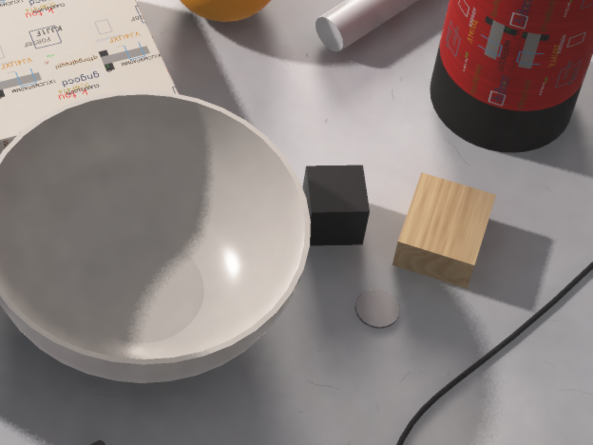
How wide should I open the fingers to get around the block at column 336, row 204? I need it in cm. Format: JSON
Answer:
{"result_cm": 3.4}
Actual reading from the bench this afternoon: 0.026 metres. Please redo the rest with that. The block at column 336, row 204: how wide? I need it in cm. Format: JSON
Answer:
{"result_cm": 2.6}
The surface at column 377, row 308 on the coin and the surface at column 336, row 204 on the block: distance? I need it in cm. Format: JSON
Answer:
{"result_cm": 4.8}
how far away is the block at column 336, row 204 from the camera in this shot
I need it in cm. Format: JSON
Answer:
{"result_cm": 75.4}
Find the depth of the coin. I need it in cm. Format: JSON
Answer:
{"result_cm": 74.9}
